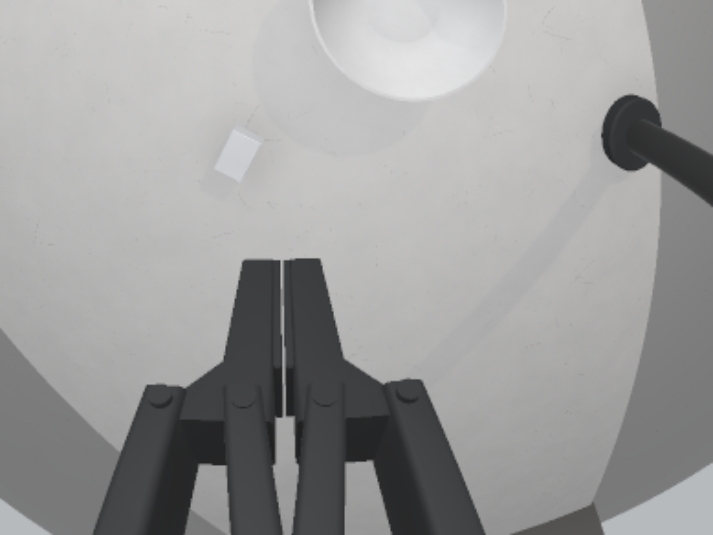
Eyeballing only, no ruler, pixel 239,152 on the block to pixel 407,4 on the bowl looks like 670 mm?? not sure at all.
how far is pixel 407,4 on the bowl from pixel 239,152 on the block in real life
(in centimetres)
21.8
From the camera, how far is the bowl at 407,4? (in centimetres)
32.8
